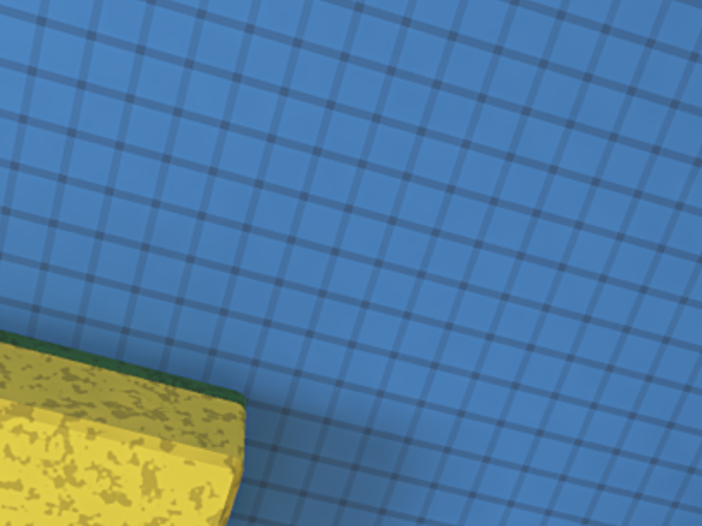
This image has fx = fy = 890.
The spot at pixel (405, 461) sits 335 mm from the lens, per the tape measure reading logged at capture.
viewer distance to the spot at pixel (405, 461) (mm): 335
